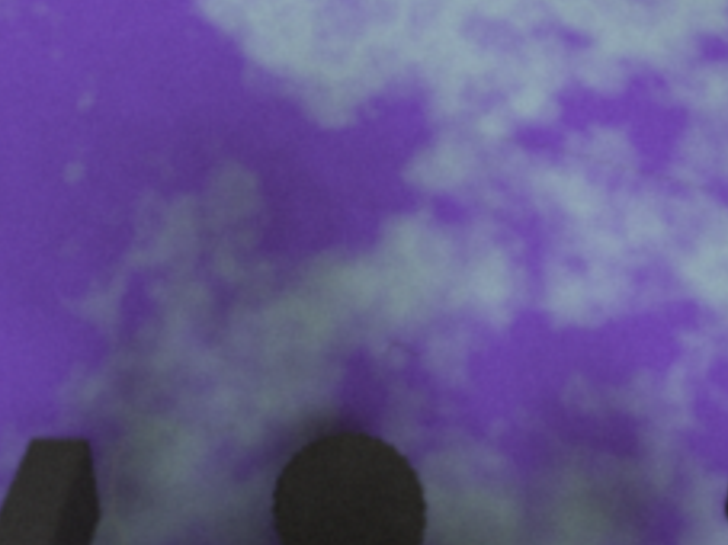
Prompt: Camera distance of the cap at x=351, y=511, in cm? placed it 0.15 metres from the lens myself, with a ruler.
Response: 15 cm

